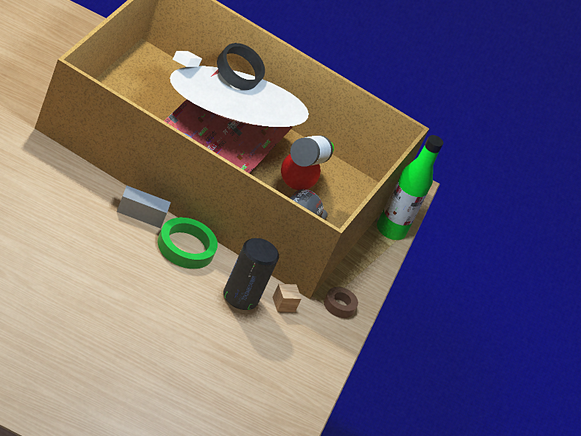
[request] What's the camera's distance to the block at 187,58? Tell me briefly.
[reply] Around 409 cm.
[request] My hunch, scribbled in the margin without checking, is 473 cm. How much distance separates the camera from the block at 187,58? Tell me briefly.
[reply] Around 409 cm.
